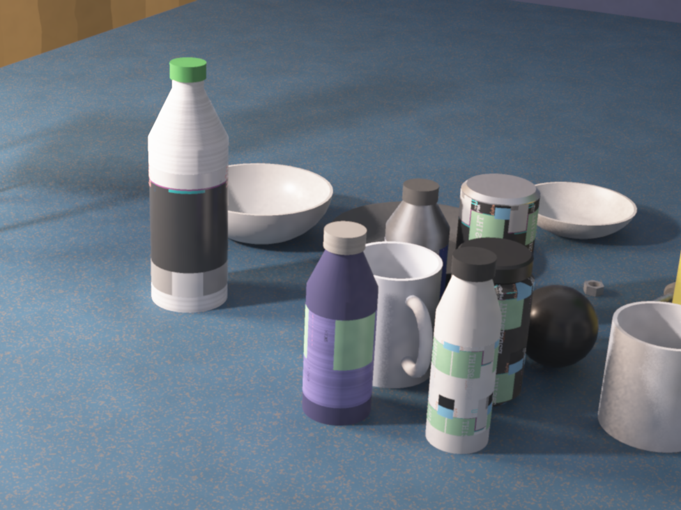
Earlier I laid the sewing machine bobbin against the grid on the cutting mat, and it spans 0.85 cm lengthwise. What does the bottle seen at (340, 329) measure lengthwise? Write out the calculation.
Distance from the camera ≈ 87.4 cm
Edges: (334, 425), (346, 221)
Span in the image = √((346 - 334)² + (425 - 221)²) = 204 px
Focal length ≈ 1210 px
Real span = distance from the camera · span in the image / focal length = 87.4 · 204 / 1210 = 14.7 cm
